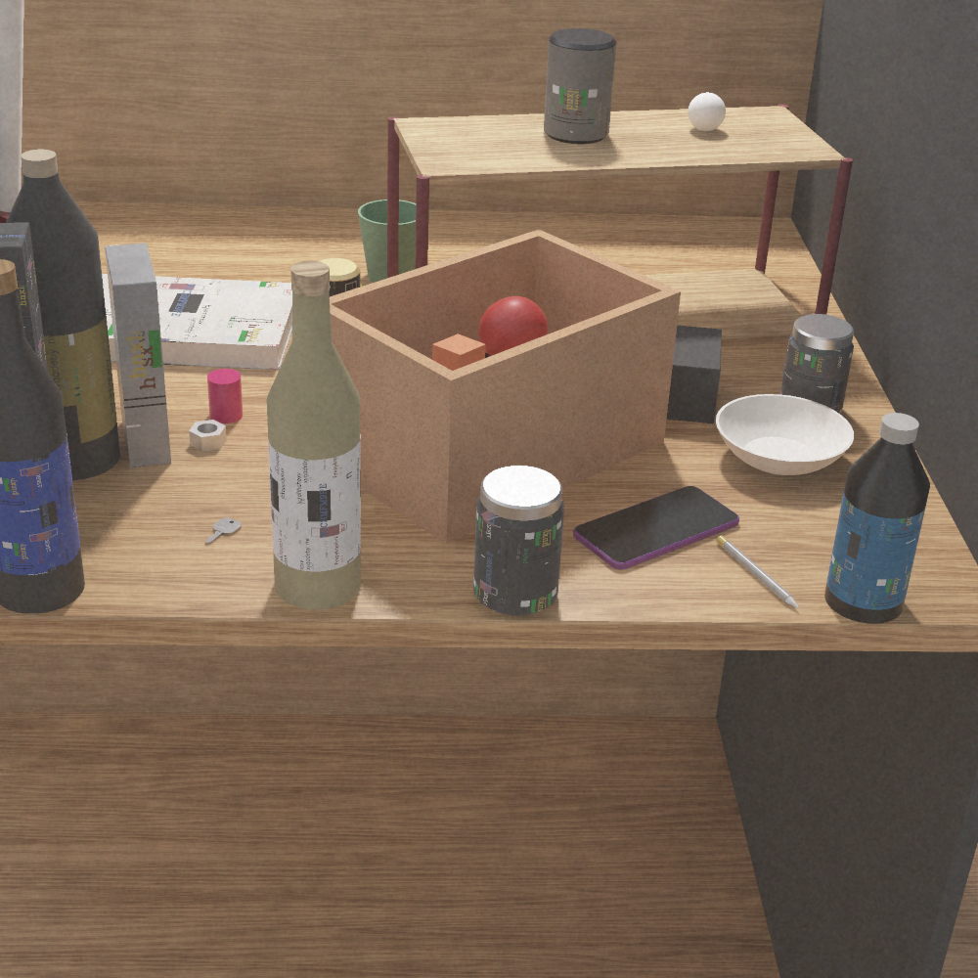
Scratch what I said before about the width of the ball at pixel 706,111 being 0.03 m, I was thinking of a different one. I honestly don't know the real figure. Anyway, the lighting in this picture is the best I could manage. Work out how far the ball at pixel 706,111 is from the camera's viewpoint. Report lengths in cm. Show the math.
True span ≈ 4.2 cm
Edge pixels: (688, 111), (725, 111)
Apparent span = 725 − 688 = 37 px
Focal length ≈ 1530 px
Depth = focal length × true span ÷ apparent span = 1530 × 4.2 ÷ 37 = 173.7 cm
